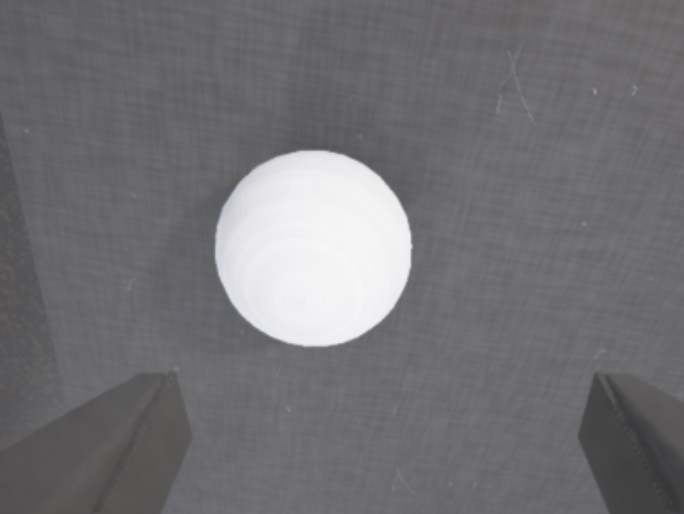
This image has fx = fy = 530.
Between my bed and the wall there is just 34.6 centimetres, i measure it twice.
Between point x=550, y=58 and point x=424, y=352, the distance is 13.4 centimetres.
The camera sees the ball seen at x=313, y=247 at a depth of 15.2 centimetres.
